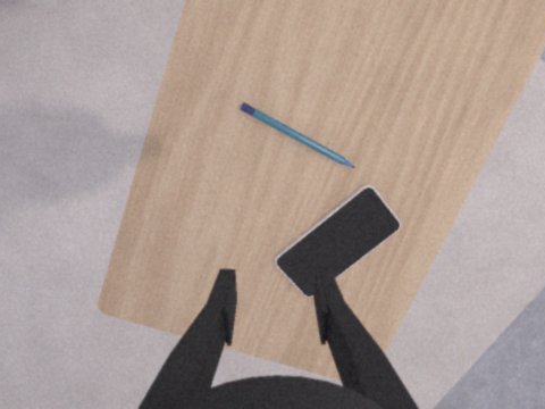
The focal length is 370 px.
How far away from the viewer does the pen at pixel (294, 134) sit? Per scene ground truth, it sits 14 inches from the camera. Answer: 14 inches
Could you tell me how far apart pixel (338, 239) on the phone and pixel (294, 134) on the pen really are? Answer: About 4.7 inches
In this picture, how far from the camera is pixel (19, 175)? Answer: About 14.1 inches
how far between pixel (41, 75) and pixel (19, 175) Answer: About 3.9 inches
